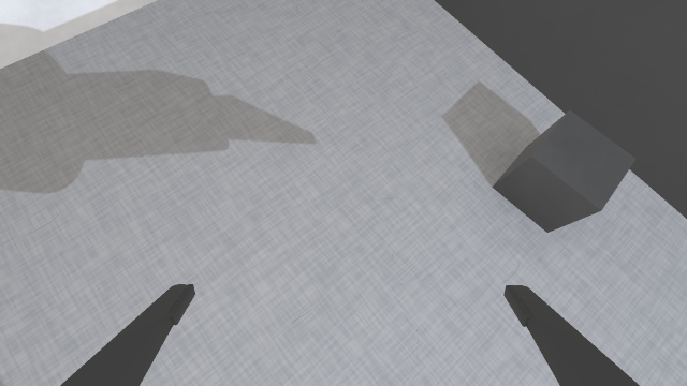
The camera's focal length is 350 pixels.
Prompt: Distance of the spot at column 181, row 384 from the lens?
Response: About 18.1 centimetres.

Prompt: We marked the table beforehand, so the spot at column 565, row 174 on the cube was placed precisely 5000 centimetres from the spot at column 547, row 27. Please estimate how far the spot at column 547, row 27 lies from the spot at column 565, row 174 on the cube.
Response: About 34.8 centimetres, going by the photo. Is 5000 centimetres a typo?

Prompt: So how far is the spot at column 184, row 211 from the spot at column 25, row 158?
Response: About 10.6 centimetres.

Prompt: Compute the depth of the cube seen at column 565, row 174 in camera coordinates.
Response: About 19.6 centimetres.

